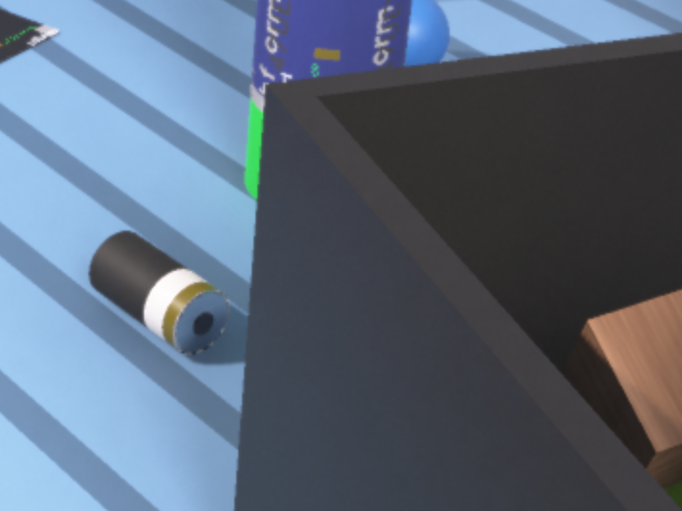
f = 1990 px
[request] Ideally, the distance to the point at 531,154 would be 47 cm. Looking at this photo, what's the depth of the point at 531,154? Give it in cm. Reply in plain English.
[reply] The camera sees the point at 531,154 at a depth of 55.2 cm.
